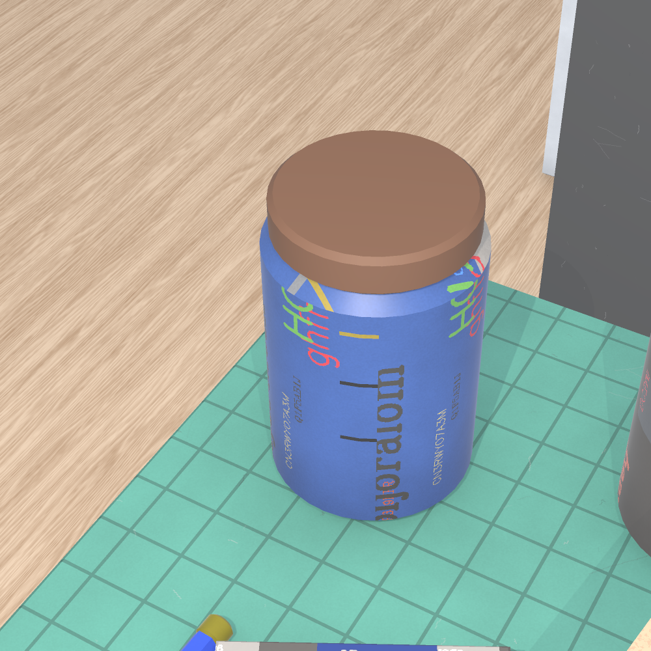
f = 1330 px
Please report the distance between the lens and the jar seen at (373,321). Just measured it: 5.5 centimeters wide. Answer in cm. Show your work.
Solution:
Real size ~ 5.5 cm (given)
Edge pixels: (265, 331), (484, 318)
Apparent size = sqrt((484 - 265)**2 + (331 - 318)**2) = 219 px
Depth = focal length * real size / apparent size = 1330 * 5.5 / 219 = 33.4 cm
